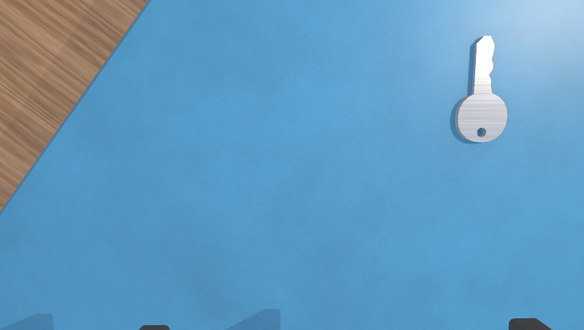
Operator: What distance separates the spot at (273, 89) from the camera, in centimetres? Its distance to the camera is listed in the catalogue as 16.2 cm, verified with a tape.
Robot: 16.2 cm
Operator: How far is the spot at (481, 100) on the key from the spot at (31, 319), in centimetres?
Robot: 22.2 cm
